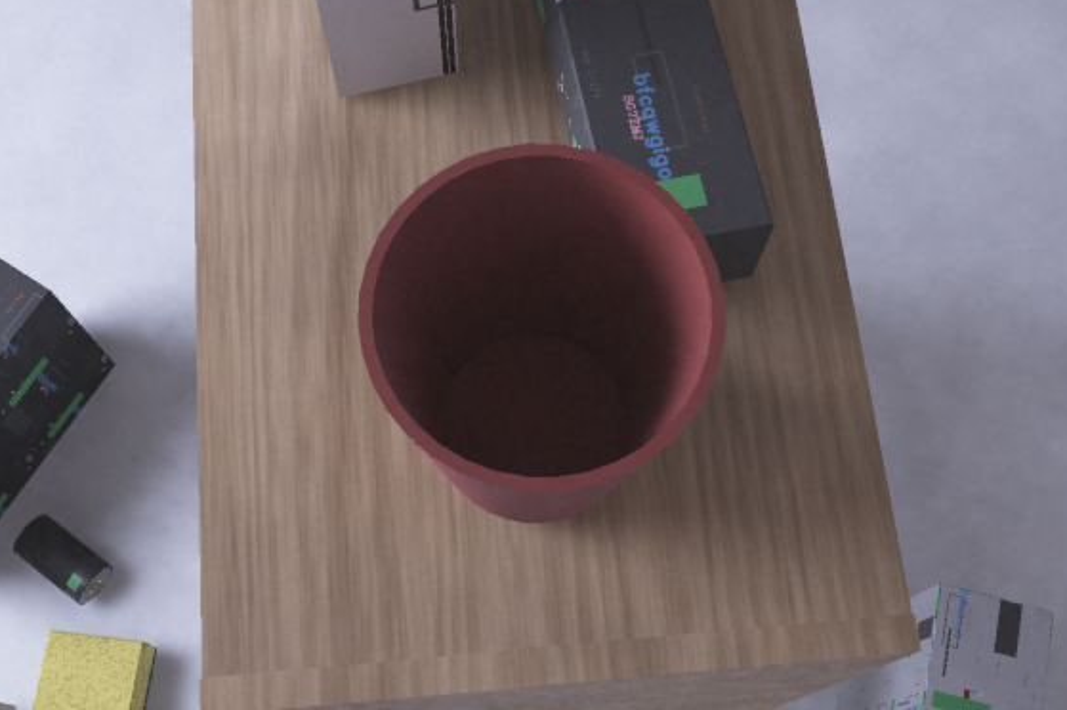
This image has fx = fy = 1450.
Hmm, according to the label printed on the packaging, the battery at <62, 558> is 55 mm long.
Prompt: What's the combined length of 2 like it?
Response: 110 mm.

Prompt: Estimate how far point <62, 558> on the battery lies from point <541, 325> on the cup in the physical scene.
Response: About 577 mm.

